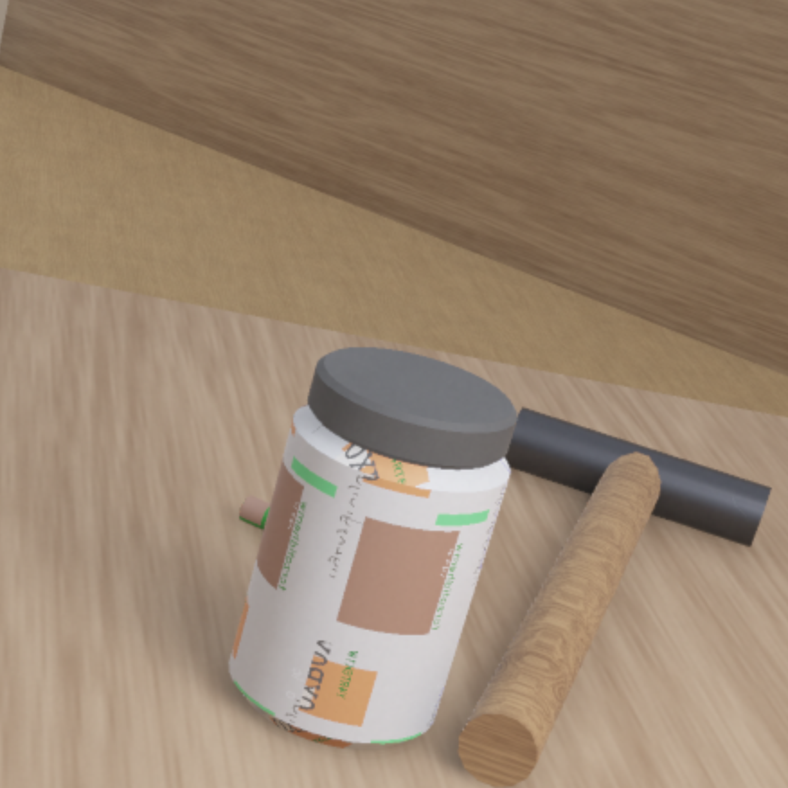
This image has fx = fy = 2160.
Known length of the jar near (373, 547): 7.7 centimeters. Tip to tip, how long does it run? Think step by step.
Real span = 7.7 cm (as stated)
There's nothing to calculate: the length is 7.7 cm.
